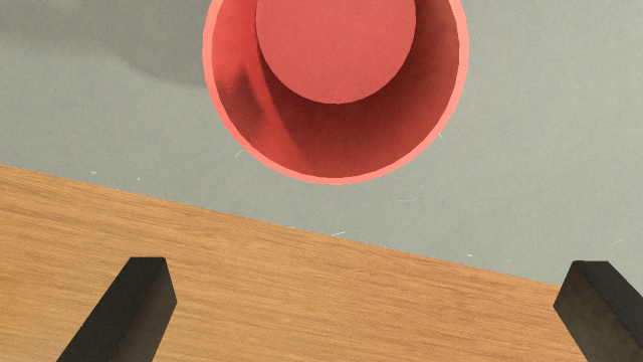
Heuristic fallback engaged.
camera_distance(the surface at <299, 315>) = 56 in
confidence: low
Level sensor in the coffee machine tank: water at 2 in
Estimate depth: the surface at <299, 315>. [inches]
Its depth is about 62.5 in.
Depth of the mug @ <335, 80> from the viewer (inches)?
8.5 in or so.
